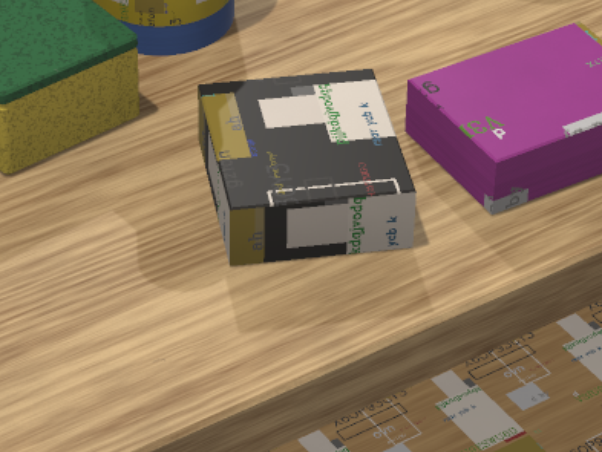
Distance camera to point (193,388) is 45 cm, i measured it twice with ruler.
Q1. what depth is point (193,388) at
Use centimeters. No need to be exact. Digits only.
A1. 45

